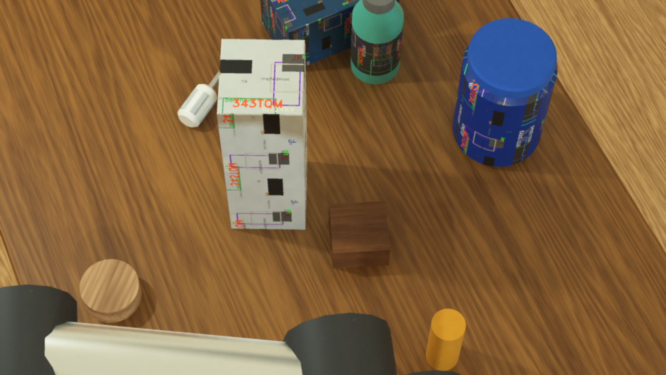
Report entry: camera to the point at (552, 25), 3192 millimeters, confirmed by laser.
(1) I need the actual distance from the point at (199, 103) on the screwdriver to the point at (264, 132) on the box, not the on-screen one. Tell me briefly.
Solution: Straight line: 266 millimeters.
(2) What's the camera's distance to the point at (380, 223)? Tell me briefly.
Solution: 1604 millimeters.
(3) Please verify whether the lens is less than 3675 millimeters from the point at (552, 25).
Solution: Yep
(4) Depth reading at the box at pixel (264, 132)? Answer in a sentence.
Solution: The depth is 1446 millimeters.
